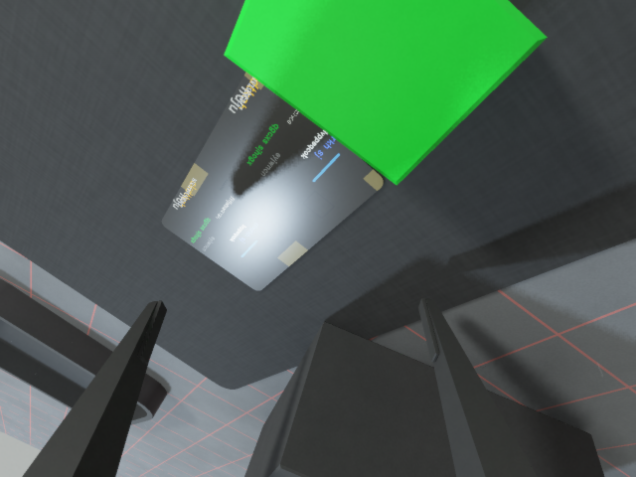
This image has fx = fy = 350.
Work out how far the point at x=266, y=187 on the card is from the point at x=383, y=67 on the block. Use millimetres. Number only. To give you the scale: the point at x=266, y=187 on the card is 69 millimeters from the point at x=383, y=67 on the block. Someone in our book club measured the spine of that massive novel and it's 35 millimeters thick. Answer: 69
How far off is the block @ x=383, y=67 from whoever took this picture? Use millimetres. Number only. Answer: 66
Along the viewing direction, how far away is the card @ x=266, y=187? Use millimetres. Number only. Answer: 126
